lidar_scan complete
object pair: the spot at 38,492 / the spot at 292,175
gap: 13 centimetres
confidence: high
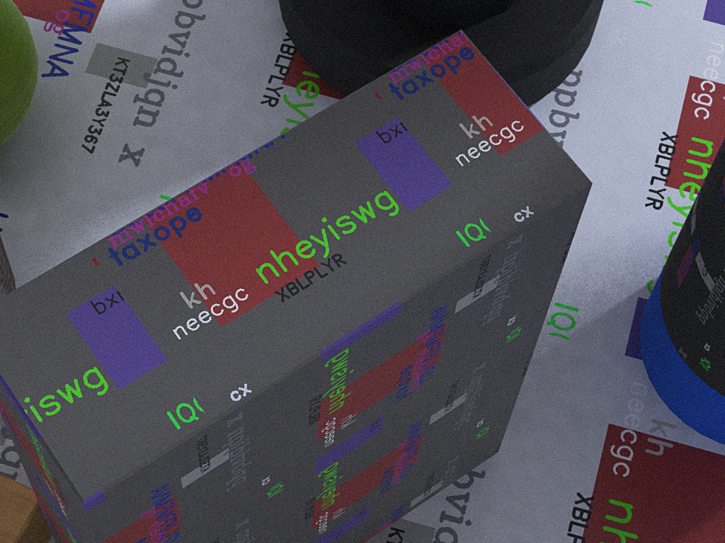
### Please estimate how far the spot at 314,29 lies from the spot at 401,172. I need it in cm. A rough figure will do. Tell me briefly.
21 centimetres

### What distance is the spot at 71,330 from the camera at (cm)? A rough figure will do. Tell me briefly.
36 centimetres.

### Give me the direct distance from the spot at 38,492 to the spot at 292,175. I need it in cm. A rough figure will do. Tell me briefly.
It's 13 centimetres.

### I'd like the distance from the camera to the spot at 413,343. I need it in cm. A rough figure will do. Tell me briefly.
40 centimetres.

